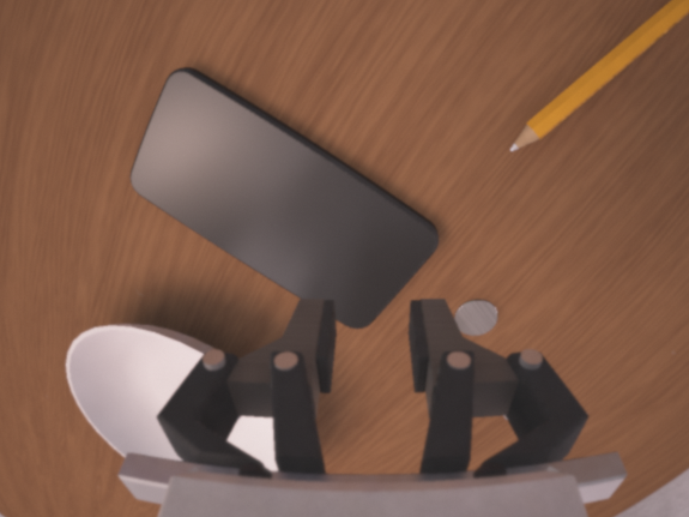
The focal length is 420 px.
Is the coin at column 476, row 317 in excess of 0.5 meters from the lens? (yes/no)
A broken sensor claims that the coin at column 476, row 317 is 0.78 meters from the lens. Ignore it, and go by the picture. no
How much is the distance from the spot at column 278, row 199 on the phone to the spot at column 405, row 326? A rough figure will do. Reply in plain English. 0.1 meters
